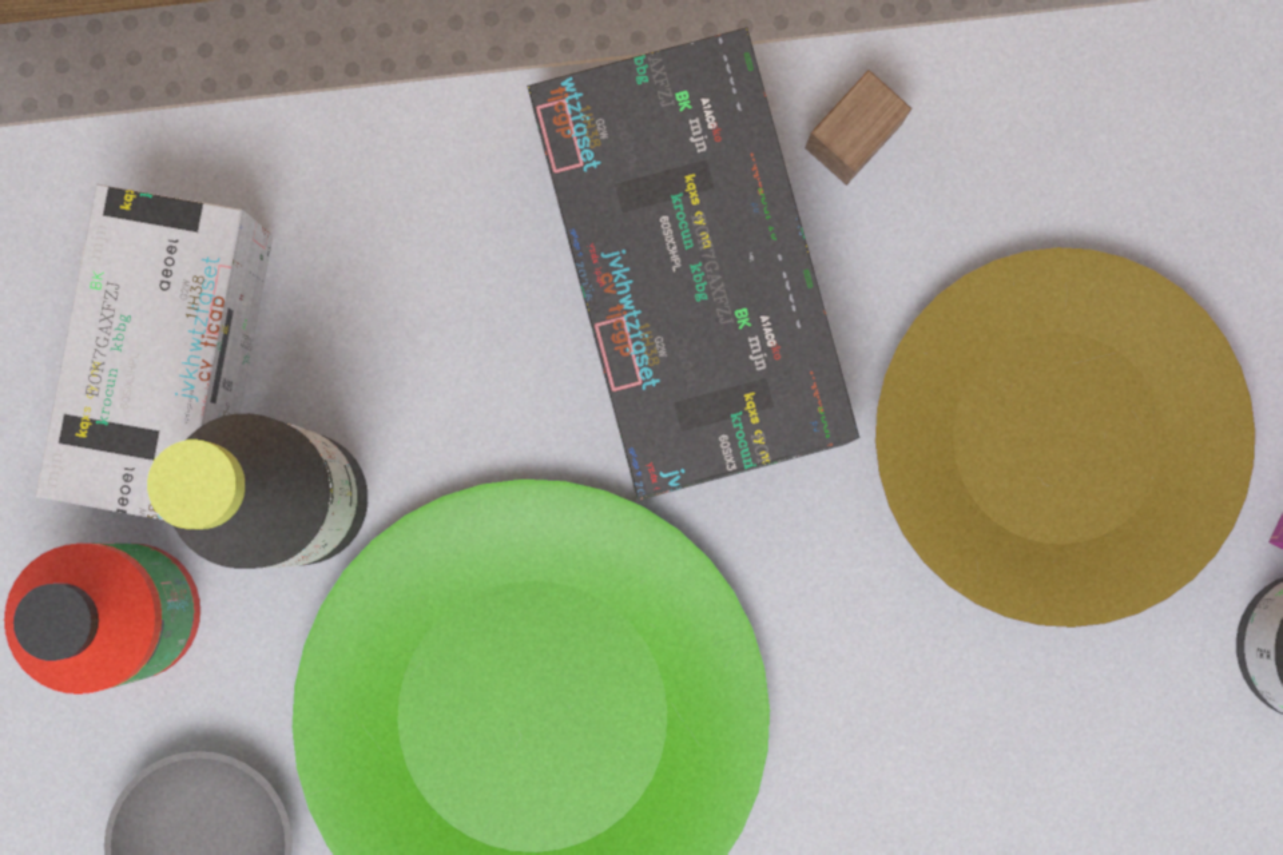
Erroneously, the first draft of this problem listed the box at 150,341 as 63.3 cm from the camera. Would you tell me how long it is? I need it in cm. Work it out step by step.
Distance ≈ 86.1 cm
Edge pixels: (126, 512), (186, 200)
Size in the image = √((186 - 126)² + (512 - 200)²) = 318 px
Focal length ≈ 2080 px
Real size = distance · size in the image / focal length = 86.1 · 318 / 2080 = 13.2 cm
